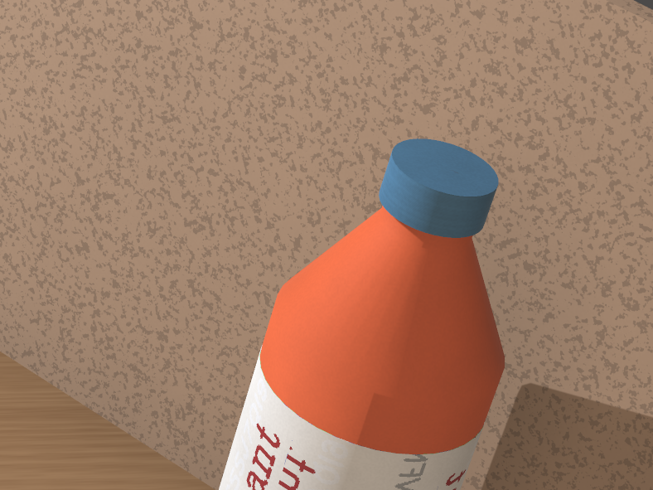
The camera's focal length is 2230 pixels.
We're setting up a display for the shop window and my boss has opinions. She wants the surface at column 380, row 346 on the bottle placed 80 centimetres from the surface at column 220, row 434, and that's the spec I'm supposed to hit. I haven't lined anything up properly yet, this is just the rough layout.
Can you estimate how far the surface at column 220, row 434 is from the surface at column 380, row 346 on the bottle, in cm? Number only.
15.8
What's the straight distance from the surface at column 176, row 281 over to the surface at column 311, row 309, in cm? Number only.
13.4
